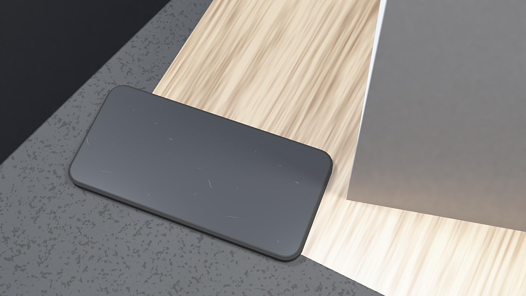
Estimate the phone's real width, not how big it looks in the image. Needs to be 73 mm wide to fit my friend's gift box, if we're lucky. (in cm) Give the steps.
Depth ~ 42.1 cm
Edge pixels: (180, 224), (220, 116)
Size in the image = sqrt((220 - 180)**2 + (224 - 116)**2) = 115 px
Focal length ~ 710 px
Actual size = depth * size in the image / focal length = 42.1 * 115 / 710 = 6.8 cm
